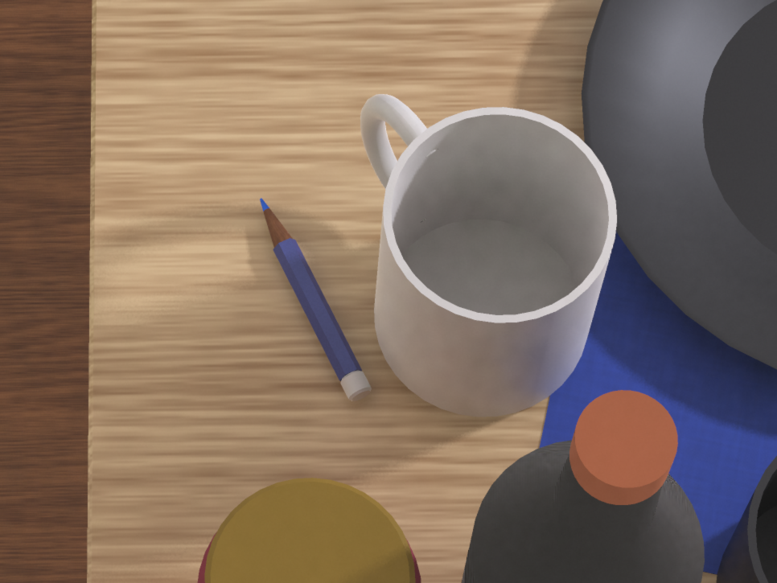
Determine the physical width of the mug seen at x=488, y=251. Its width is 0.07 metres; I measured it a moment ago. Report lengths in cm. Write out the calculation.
Real size = 7.0 cm (your figure)
No estimate is needed, so the answer is 7.0 cm.
